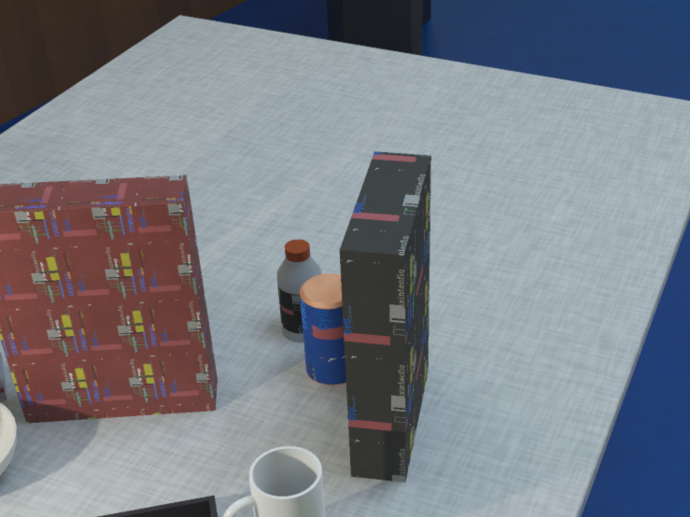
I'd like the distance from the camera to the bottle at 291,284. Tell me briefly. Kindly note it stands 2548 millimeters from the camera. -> The distance between the lens and the bottle at 291,284 is 2548 millimeters.
